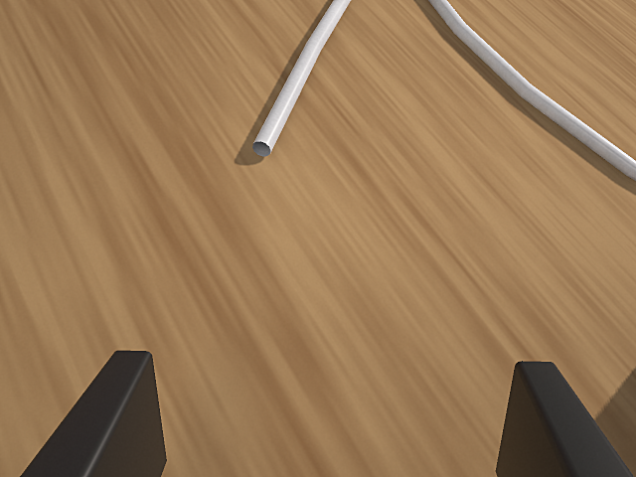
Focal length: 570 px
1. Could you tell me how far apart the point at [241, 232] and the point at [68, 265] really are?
Approx. 1.5in
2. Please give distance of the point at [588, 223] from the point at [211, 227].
Approx. 4.1in
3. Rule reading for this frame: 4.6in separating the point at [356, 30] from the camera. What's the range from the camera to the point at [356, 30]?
4.6in
